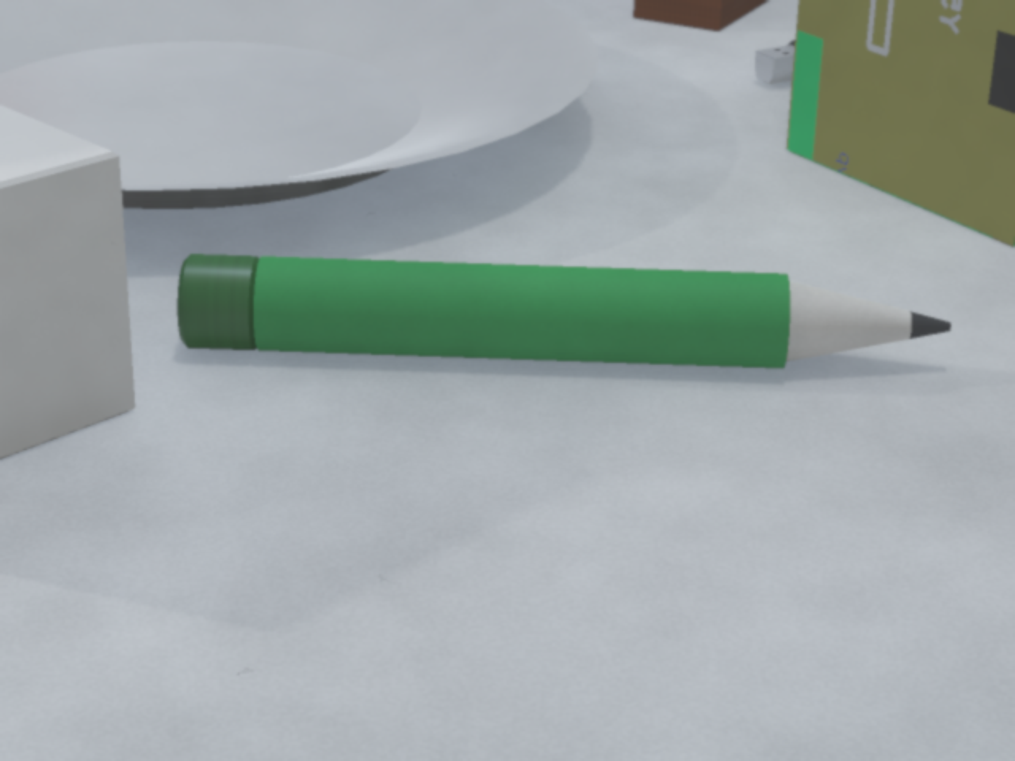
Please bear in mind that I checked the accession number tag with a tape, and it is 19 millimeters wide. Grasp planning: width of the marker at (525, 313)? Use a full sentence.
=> The true width of the marker at (525, 313) is 17 millimeters.
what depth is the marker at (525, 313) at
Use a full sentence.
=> The depth of the marker at (525, 313) is 376 millimeters.
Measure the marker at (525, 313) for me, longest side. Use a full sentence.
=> The overall length of the marker at (525, 313) works out to 143 millimeters.
